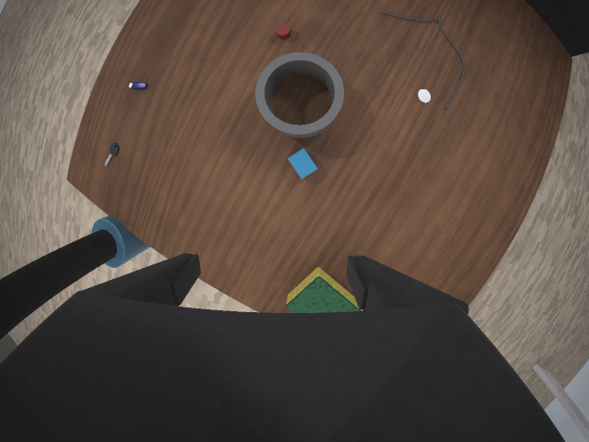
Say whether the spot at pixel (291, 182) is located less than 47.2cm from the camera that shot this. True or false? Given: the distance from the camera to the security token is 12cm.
true
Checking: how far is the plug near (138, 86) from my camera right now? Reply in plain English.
Seen from the camera, the plug near (138, 86) lies at a depth of 28.5cm.
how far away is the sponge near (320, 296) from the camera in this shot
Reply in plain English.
The camera is separated from the sponge near (320, 296) by 31.3cm.
